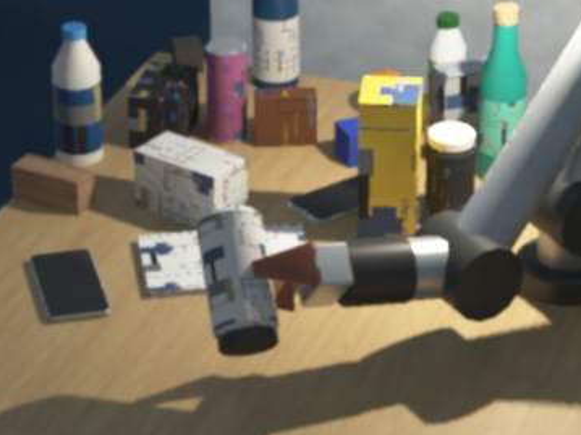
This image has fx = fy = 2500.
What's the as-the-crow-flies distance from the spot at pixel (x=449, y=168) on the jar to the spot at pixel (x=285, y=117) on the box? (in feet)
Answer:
The distance is about 1 foot.
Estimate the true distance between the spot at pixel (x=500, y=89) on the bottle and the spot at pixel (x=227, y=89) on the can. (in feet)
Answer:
1.2 feet or so.
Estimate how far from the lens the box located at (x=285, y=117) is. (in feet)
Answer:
10.6 feet from the camera.
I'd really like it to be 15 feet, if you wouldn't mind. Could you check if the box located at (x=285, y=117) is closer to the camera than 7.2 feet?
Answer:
No
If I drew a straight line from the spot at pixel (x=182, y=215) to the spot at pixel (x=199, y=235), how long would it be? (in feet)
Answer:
Just about 1.2 feet.
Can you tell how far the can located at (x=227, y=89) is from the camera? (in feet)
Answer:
It's 10.6 feet away.
